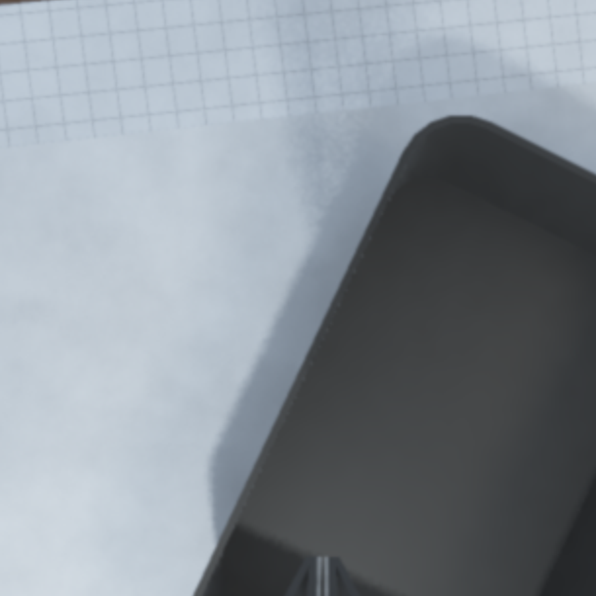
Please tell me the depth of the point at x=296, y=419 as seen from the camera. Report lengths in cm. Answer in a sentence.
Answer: The camera is separated from the point at x=296, y=419 by 20.7cm.
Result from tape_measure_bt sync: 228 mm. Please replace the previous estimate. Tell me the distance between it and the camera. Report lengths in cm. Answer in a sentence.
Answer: The depth of the point at x=296, y=419 is 22.8cm.
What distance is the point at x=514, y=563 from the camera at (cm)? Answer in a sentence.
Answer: The camera sees the point at x=514, y=563 at a depth of 20.8cm.
